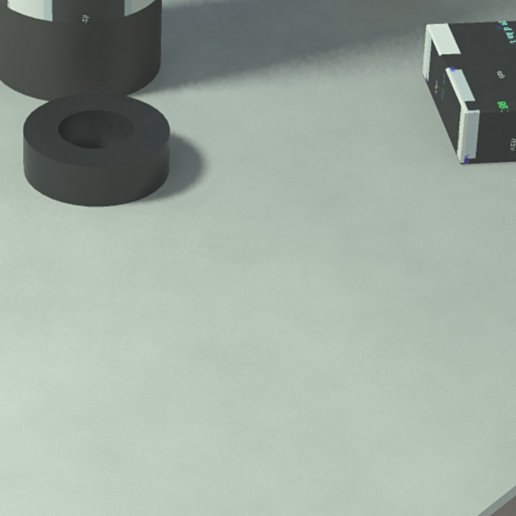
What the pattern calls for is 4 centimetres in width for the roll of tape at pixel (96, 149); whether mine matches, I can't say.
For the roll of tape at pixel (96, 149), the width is 6 centimetres.
